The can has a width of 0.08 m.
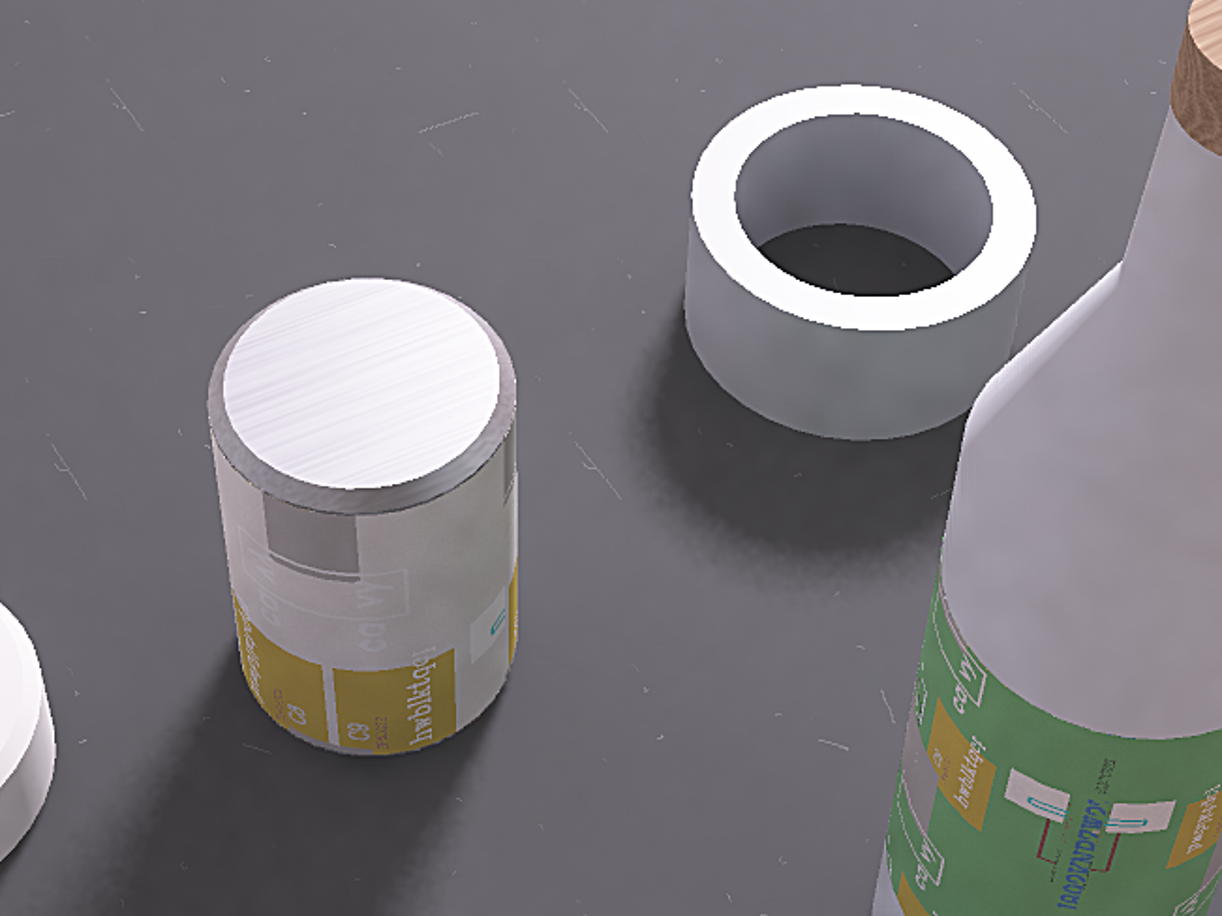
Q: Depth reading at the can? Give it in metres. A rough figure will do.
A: ~0.66 m.
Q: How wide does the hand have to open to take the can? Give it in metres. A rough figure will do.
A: 0.08 m.
